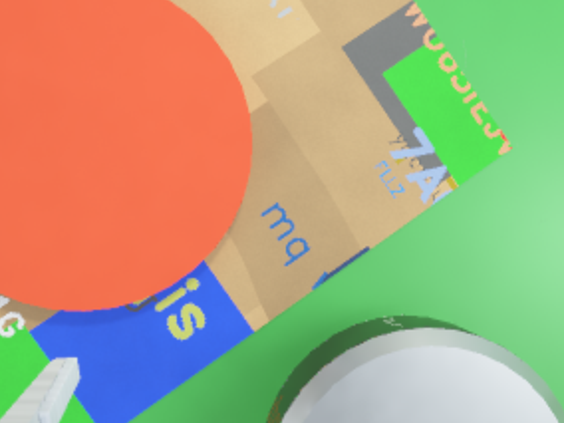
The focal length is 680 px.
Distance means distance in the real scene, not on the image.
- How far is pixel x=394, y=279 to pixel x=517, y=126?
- 6.2 centimeters
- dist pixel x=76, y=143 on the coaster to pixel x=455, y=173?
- 11.3 centimeters
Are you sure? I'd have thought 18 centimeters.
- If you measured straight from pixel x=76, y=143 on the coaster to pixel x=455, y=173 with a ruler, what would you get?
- 11.3 centimeters
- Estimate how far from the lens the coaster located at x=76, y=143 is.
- 19.9 centimeters
